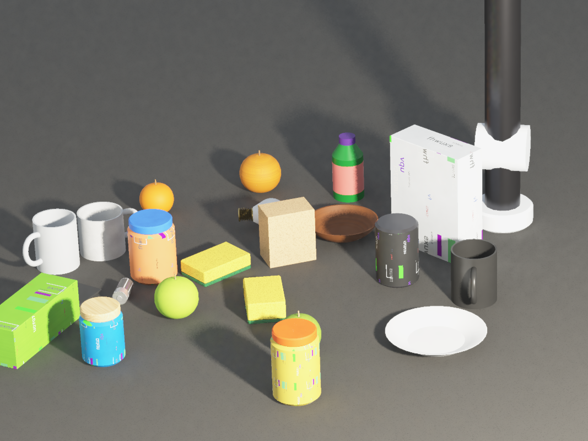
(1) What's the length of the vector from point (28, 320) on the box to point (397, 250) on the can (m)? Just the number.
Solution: 0.64
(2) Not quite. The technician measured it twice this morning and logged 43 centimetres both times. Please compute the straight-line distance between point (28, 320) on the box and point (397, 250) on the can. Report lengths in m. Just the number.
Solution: 0.43
